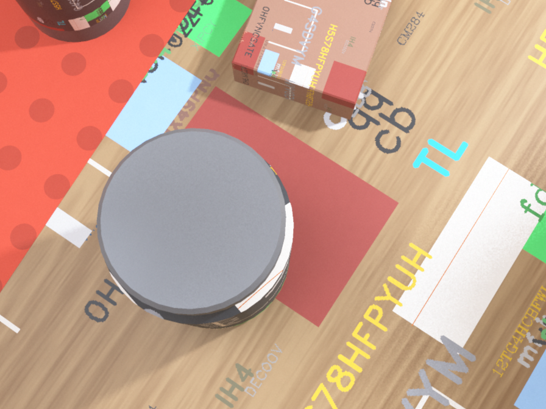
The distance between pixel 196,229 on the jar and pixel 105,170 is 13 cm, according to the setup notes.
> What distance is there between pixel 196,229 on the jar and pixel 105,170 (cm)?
13 cm
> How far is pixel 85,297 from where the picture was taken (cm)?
34 cm
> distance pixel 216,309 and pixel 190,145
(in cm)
5.9 cm
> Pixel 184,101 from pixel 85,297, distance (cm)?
11.2 cm
